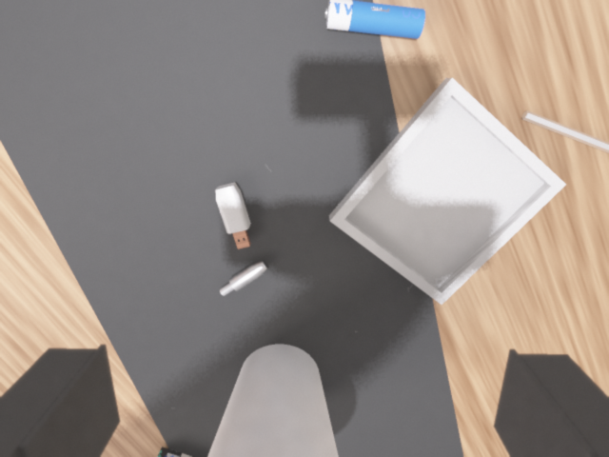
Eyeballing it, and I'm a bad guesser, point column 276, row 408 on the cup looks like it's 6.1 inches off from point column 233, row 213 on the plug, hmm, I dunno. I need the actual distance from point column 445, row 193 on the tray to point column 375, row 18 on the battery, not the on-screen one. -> 4.3 inches
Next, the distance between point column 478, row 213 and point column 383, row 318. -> 3.8 inches
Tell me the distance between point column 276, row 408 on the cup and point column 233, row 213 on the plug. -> 4.5 inches
